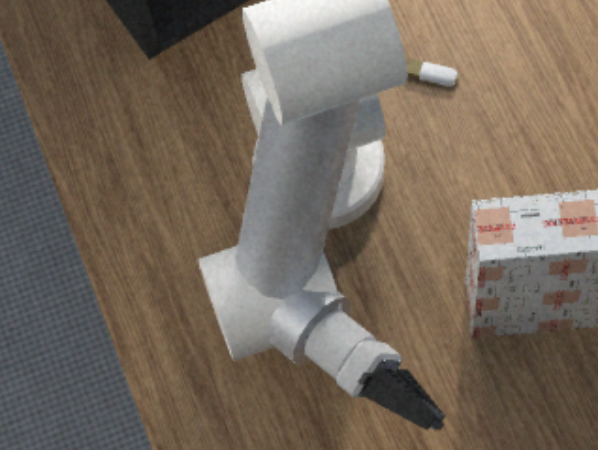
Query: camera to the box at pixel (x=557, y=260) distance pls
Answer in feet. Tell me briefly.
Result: Somewhere near 5.5 ft.
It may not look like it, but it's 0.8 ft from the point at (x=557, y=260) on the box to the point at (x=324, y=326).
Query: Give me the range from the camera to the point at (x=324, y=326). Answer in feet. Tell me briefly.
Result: Depth: 5.9 ft.
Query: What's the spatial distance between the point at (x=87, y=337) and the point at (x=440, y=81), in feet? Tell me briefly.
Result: It comes to 3.3 ft.
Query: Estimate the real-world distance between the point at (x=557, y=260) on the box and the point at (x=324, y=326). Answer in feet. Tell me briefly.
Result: The stated value is 0.8 ft.
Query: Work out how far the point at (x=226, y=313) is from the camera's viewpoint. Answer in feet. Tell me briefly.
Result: The camera is 5.9 ft from the point at (x=226, y=313).
